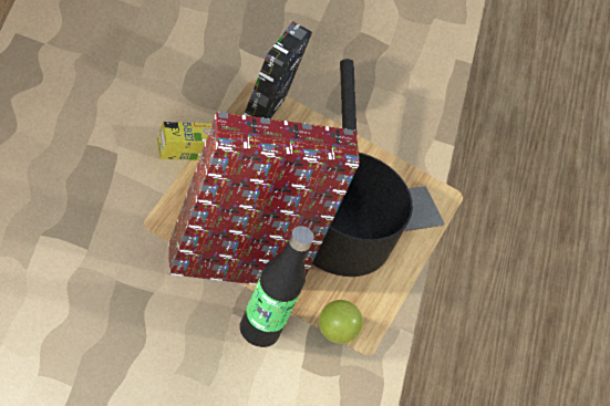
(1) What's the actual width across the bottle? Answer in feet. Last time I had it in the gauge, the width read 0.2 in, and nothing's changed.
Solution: I think there's been a mix-up: it looks like 0.2 feet, not 0.2 in.
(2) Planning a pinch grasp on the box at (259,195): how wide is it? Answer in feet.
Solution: 0.7 feet.
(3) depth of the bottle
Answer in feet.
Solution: 8.1 feet.
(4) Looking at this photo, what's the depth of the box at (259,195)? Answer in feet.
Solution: 8.1 feet.
